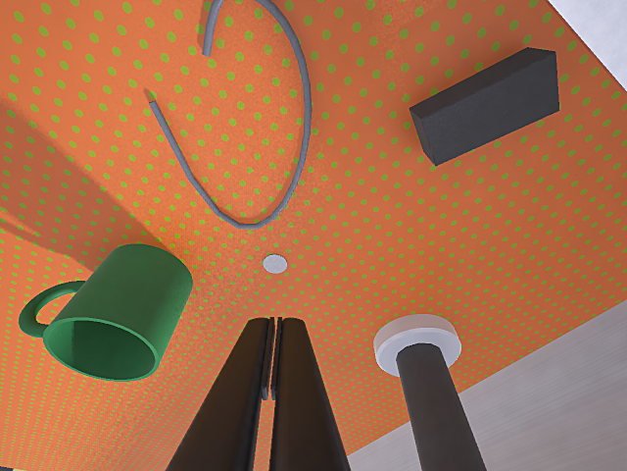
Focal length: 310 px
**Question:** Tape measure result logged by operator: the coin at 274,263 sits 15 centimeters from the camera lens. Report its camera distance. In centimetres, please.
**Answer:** 15 centimeters.

